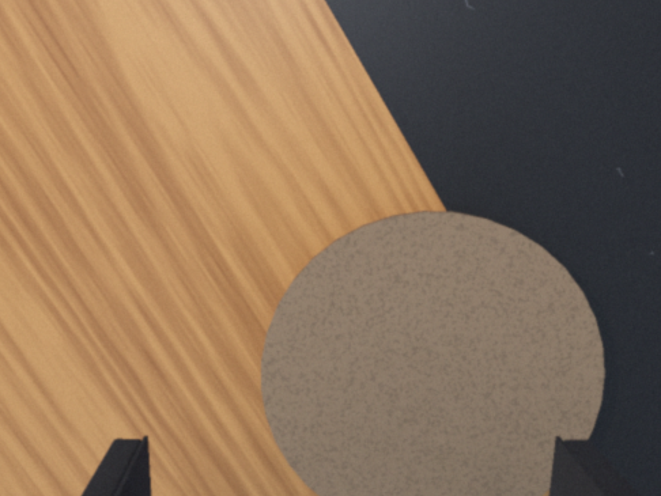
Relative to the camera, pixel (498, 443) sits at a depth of 7 in.
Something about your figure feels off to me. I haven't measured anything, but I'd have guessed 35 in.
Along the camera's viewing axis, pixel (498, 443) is 7 in out.
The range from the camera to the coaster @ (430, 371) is 7 in.
